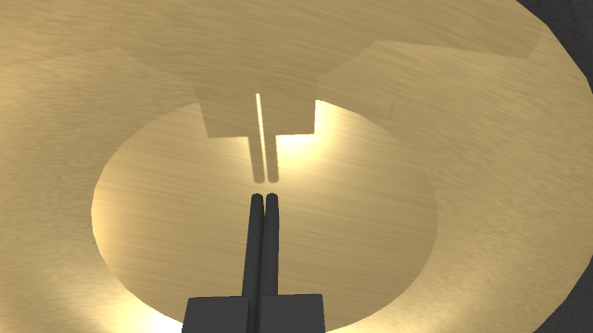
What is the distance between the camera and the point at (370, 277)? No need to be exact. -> 18cm
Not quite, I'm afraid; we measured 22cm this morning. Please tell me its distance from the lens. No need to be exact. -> 22cm
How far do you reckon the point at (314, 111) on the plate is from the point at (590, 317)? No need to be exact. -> 22cm
